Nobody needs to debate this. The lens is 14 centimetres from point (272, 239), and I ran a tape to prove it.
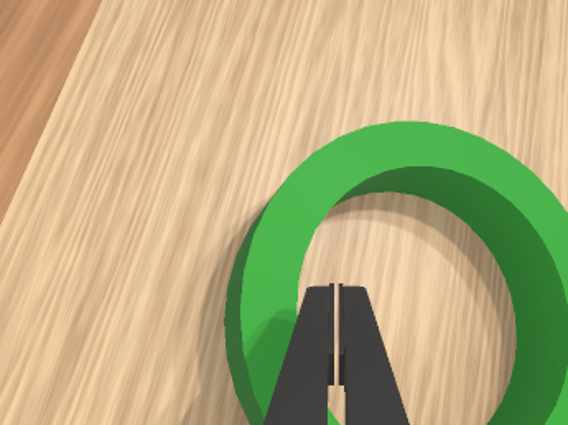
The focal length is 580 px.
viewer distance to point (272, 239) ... 14 centimetres
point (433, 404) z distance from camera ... 16.4 centimetres
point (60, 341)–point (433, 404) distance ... 10 centimetres
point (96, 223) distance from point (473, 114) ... 12.6 centimetres
